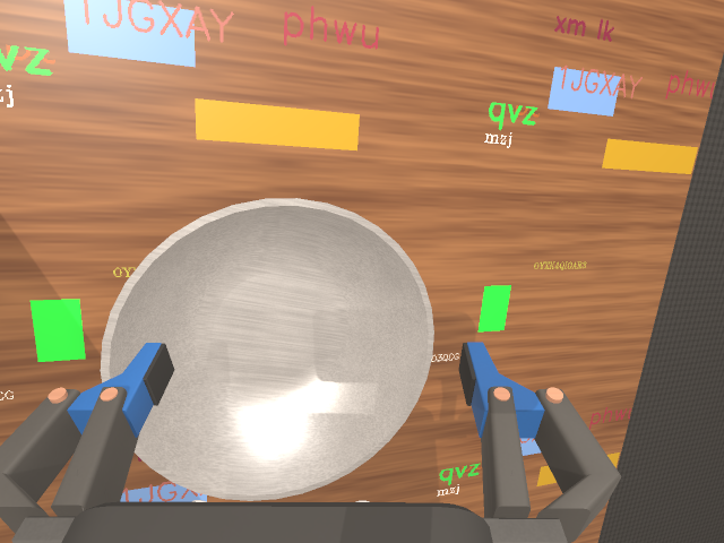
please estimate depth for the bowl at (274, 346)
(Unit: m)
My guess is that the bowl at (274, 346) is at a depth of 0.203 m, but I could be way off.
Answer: approx. 0.232 m
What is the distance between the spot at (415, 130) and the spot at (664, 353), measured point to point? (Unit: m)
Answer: approx. 1.45 m
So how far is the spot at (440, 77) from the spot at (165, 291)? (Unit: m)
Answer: approx. 0.166 m
